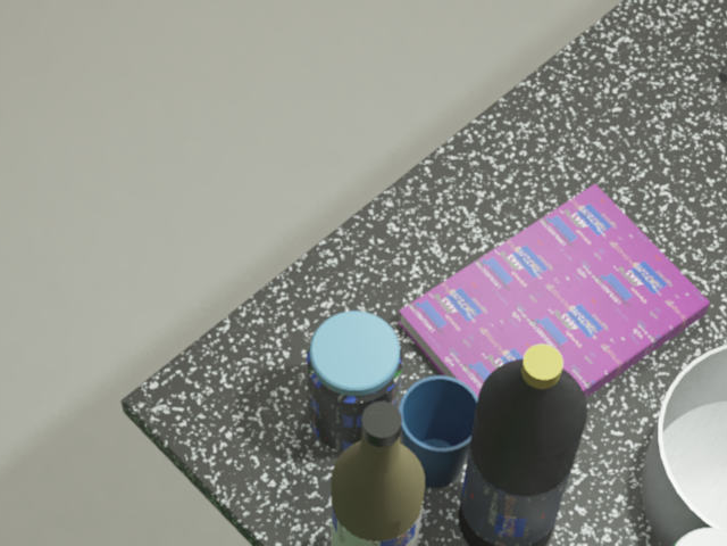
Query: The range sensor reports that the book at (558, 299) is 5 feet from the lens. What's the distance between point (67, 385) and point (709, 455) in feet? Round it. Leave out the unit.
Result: 4
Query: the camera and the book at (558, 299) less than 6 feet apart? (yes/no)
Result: yes
